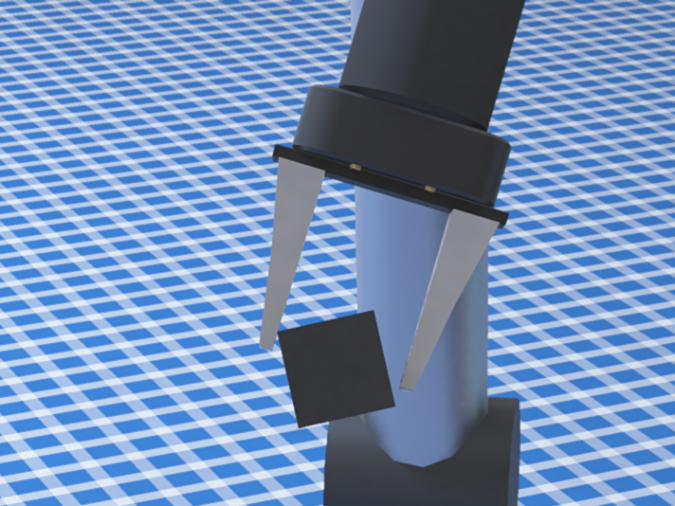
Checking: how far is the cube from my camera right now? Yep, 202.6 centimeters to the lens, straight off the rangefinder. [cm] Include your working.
Distance from the camera ≈ 202.6 cm (as stated)
There's nothing to calculate: the depth is 202.6 cm.
